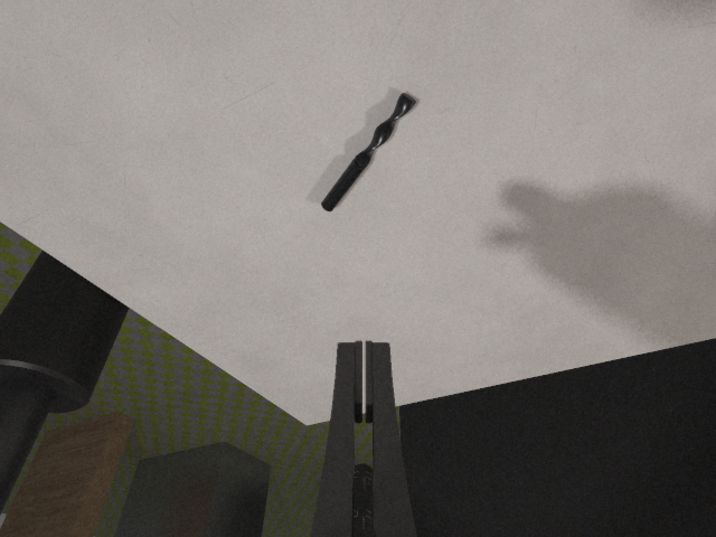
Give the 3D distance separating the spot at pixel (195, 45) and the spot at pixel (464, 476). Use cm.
59.4 centimeters.

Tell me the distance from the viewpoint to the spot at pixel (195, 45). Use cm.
18.6 centimeters.

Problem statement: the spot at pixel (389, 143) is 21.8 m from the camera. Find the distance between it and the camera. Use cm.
That 21.8 m doesn't fit this picture. I'd estimate 21.8 centimeters.

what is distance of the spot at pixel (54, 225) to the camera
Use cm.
26.3 centimeters.

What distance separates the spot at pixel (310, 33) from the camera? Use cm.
18.2 centimeters.

